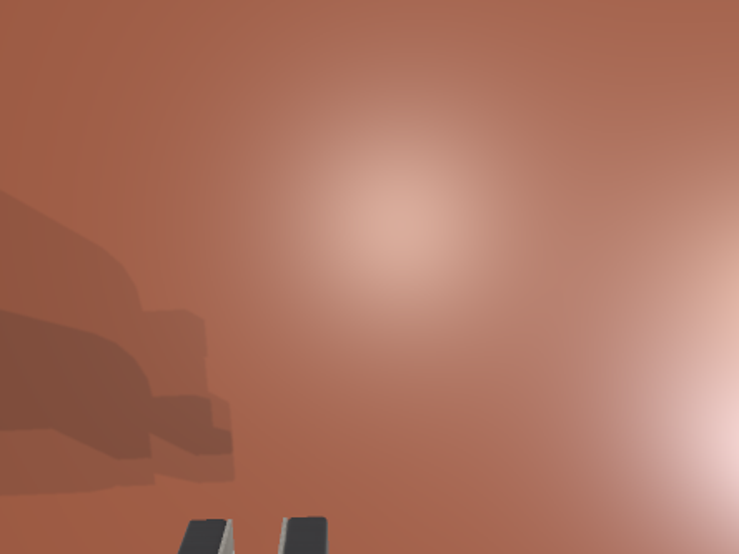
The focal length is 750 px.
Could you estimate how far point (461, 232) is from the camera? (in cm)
18.6 cm

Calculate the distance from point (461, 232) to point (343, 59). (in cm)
5.1 cm

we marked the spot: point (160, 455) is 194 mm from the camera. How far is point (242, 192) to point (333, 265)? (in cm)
2.9 cm

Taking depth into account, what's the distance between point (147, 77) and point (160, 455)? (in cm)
9.6 cm

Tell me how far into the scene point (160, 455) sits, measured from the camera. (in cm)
19.4 cm

